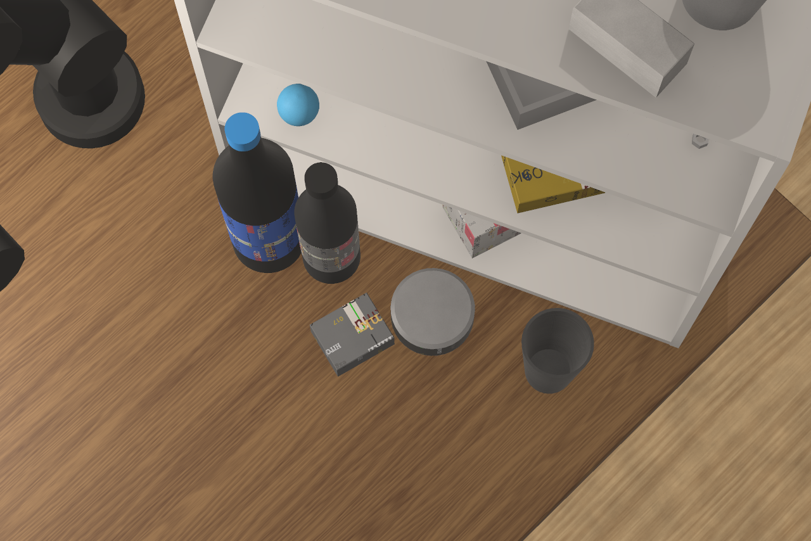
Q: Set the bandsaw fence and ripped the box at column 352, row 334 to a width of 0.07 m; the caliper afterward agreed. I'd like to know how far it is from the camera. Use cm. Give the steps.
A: Real size ≈ 7.0 cm (given)
Edges: (322, 351), (381, 317)
Size in pixels = √((381 - 322)² + (351 - 317)²) = 68 px
Focal length ≈ 1690 px
Distance from the camera = focal length · real size / size in pixels = 1690 · 7.0 / 68 = 174.0 cm
